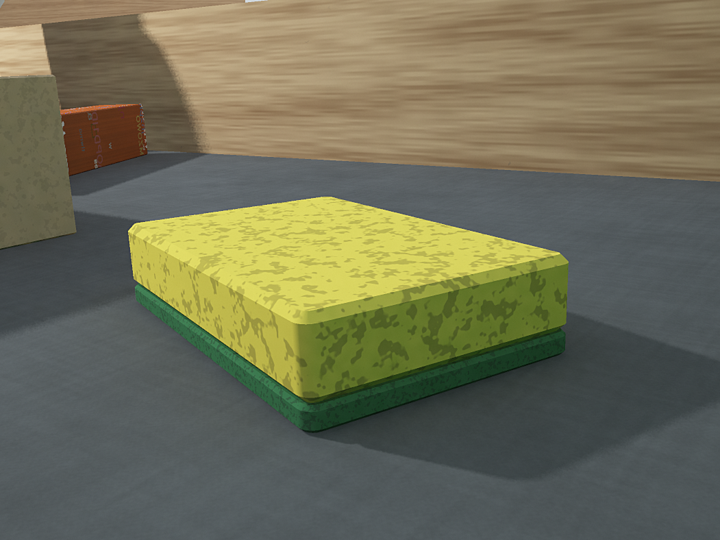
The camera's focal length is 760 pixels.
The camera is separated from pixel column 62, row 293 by 0.252 m.
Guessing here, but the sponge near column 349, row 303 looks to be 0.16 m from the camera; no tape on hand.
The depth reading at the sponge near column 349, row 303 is 0.149 m.
